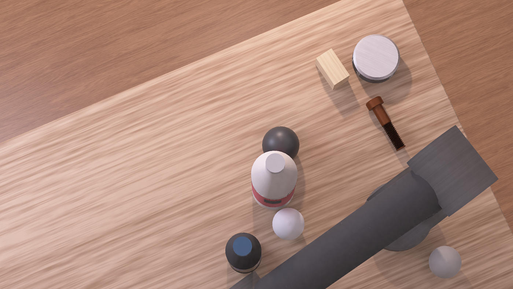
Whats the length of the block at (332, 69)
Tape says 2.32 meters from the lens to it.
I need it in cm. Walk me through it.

Depth ≈ 232.0 cm (as stated)
Edges: (322, 54), (342, 83)
Span in the image = sqrt((342 - 322)^2 + (83 - 54)^2) = 35 px
Focal length ≈ 1110 px
True span = depth * span in the image / focal length = 232.0 * 35 / 1110 = 7.3 cm
